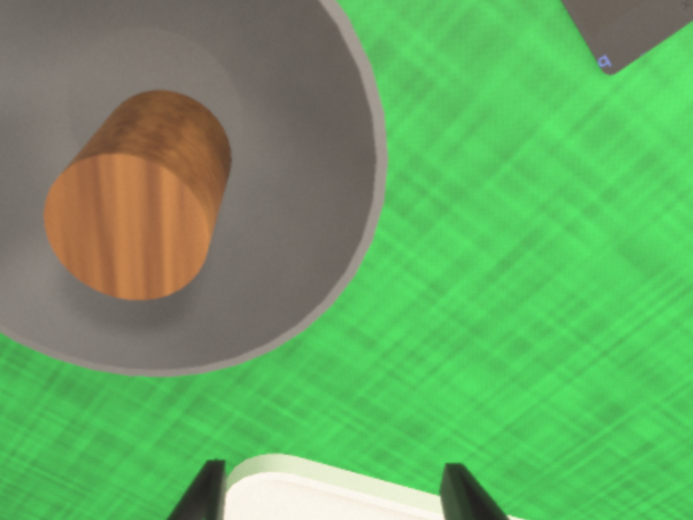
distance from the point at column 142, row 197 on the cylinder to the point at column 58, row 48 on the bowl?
0.069 metres
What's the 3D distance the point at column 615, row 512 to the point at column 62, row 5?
0.316 metres
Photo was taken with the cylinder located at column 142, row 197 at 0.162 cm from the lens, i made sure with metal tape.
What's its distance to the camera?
I think there's been a mix-up: it looks like 0.162 metres, not 0.162 cm.
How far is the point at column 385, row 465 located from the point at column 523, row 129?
0.162 metres
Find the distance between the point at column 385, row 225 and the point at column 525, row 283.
0.059 metres
